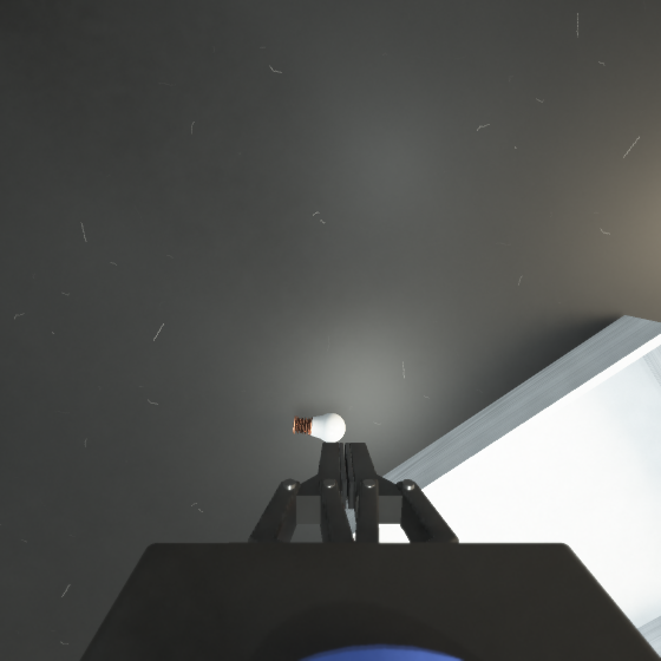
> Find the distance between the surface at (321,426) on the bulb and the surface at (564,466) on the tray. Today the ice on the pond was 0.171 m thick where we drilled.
Roughly 0.173 m
